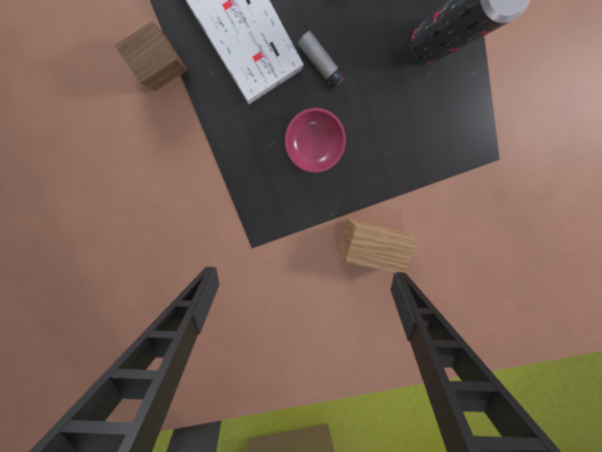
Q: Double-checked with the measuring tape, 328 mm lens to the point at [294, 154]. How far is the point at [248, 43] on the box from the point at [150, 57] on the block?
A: roughly 94 mm
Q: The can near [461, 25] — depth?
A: roughly 245 mm
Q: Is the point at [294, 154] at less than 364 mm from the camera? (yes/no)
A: yes
